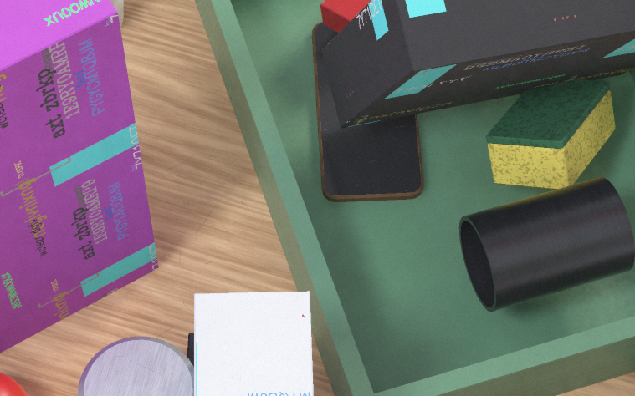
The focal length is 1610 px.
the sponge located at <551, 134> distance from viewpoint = 1.082 m
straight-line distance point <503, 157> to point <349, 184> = 0.113 m
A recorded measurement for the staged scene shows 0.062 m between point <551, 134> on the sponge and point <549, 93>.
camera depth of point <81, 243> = 1.033 m
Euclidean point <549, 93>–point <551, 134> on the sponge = 0.062 m
